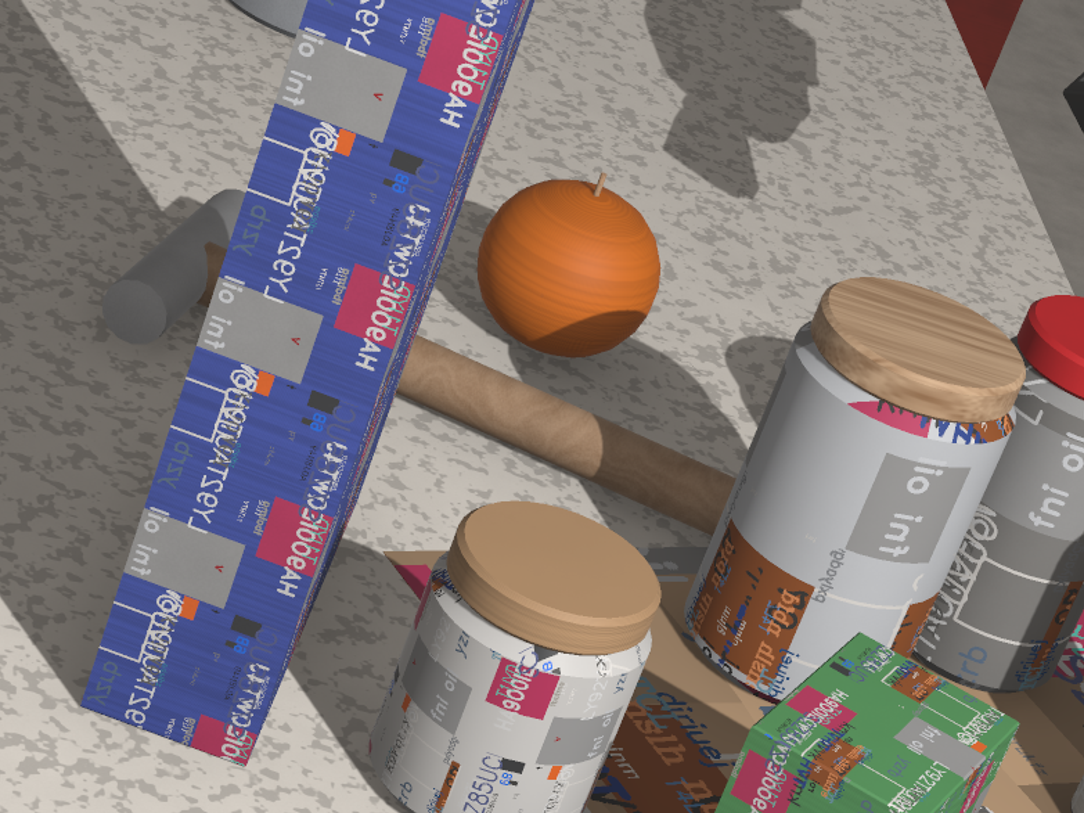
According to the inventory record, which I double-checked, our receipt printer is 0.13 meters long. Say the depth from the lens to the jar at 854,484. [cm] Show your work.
Physical size ≈ 16.0 cm
Edges: (763, 698), (942, 295)
Size in pixels = sqrt((942 - 763)^2 + (698 - 295)^2) = 441 px
Focal length ≈ 3740 px
Distance = focal length * physical size / size in pixels = 3740 * 16.0 / 441 = 135.7 cm
